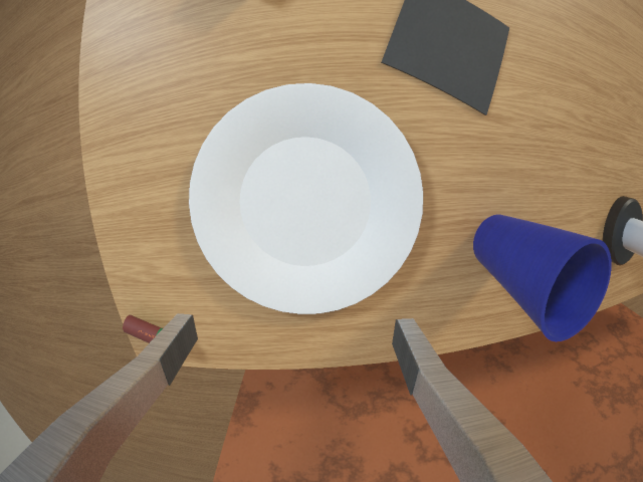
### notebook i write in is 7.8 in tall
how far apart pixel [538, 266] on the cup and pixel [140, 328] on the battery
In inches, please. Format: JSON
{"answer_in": 13.5}

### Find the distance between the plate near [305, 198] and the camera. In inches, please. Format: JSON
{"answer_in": 8.9}

